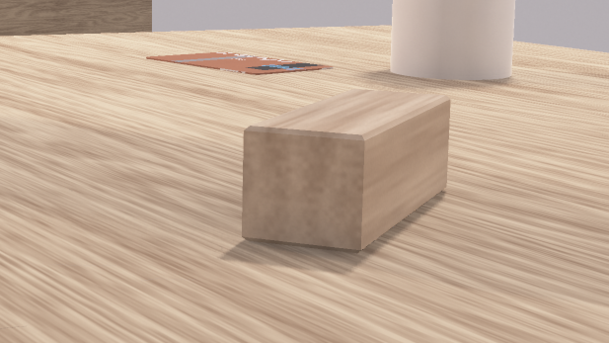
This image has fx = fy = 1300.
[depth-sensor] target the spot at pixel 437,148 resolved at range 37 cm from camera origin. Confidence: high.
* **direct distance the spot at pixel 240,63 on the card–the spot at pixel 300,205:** 40 cm
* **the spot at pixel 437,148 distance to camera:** 37 cm
